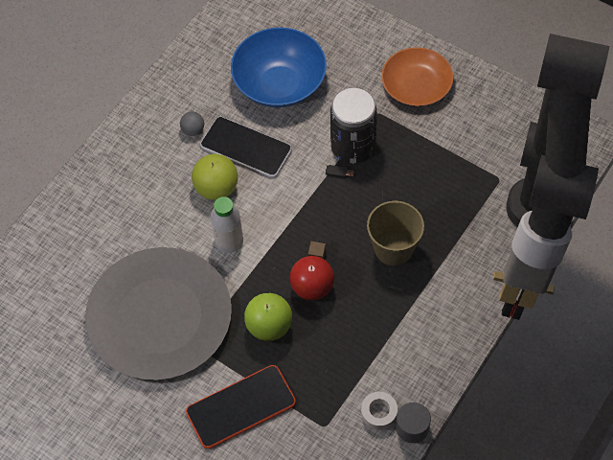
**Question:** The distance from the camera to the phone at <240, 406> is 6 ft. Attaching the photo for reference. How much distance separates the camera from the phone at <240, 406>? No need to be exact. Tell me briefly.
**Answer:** That's given as 6 ft.

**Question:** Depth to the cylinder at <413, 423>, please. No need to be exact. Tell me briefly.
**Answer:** The camera is 6 ft from the cylinder at <413, 423>.

